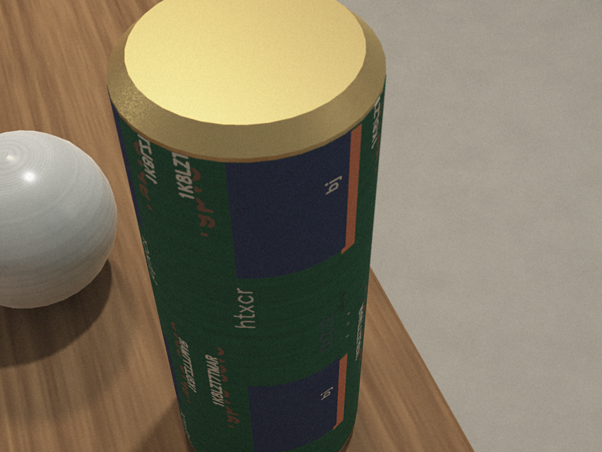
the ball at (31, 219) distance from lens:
24.5 centimeters
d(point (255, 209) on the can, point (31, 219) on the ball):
11.6 centimeters
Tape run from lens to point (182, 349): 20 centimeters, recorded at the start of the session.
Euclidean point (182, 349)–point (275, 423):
3.2 centimeters
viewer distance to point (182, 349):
20 centimeters
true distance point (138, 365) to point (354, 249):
11.7 centimeters
